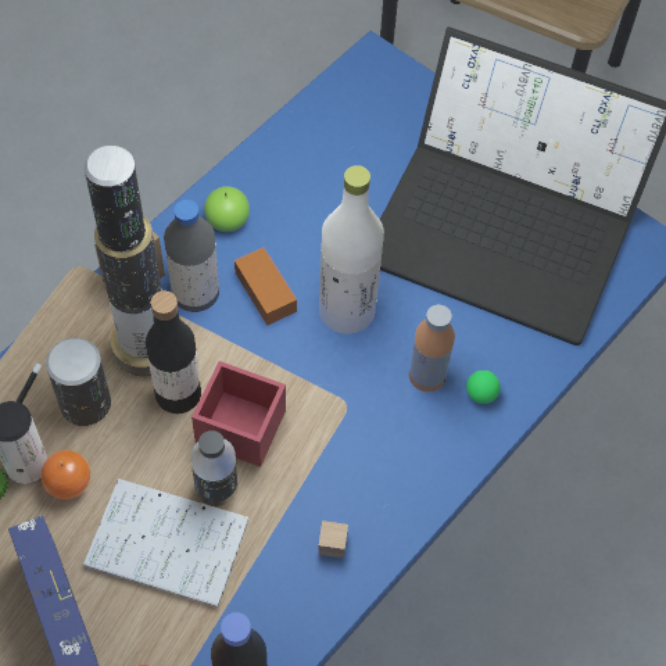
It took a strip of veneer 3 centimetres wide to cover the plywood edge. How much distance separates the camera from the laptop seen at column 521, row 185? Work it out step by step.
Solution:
Physical size ≈ 31.4 cm
Edges: (415, 152), (627, 225)
Size in pixels = sqrt((627 - 415)^2 + (225 - 152)^2) = 224 px
Focal length ≈ 1330 px
Distance from the camera = focal length * physical size / size in pixels = 1330 * 31.4 / 224 = 186.4 cm
